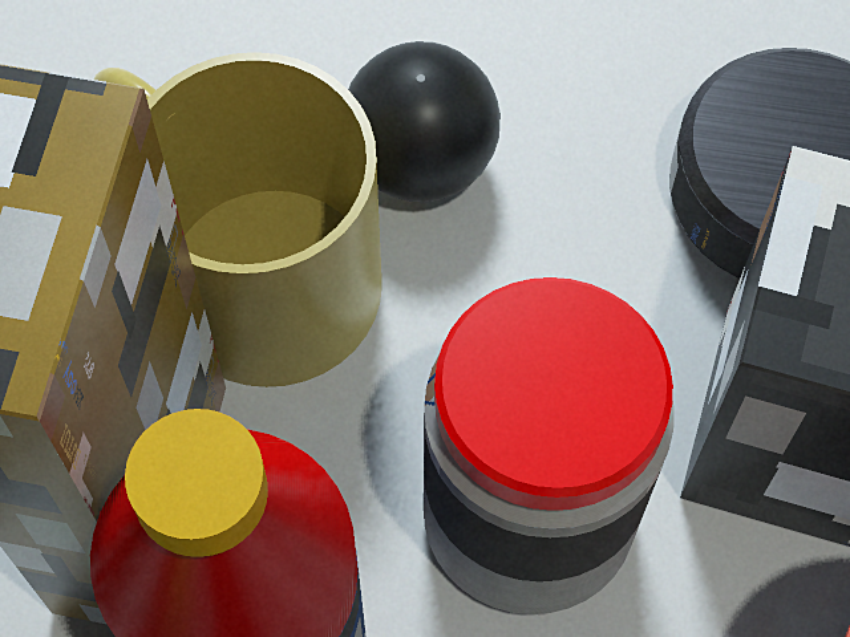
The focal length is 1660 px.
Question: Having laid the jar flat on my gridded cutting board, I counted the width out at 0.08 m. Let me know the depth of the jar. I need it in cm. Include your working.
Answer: True size = 8.0 cm, as given
Edges: (424, 445), (668, 445)
Size in pixels = 668 - 424 = 244 px
Distance = focal length * true size / size in pixels = 1660 * 8.0 / 244 = 54.4 cm
